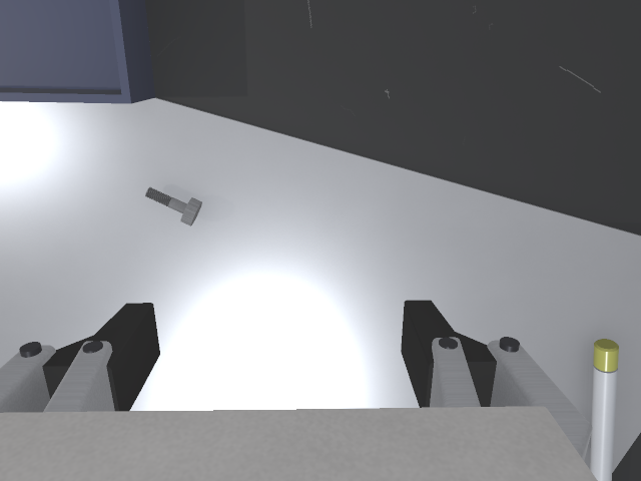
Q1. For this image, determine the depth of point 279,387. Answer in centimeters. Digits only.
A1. 25

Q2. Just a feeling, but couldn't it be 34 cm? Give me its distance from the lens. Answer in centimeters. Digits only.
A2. 25

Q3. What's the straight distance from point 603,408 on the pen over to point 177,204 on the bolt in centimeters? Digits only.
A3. 23.7

